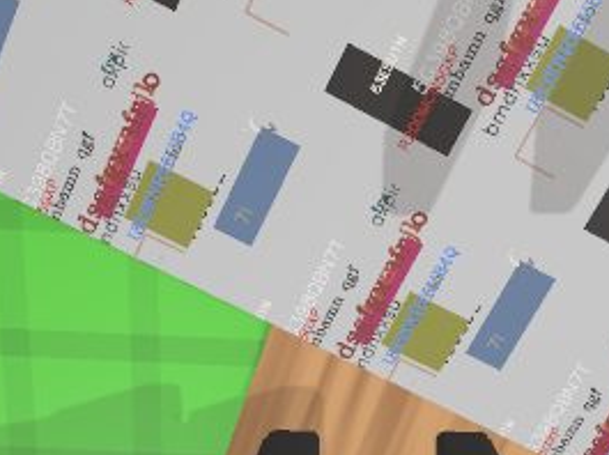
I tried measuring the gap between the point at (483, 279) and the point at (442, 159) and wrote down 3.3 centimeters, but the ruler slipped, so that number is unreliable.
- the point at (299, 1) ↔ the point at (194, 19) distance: 2.4 centimeters
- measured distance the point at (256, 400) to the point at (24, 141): 8.3 centimeters
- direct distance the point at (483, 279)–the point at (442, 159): 3.1 centimeters
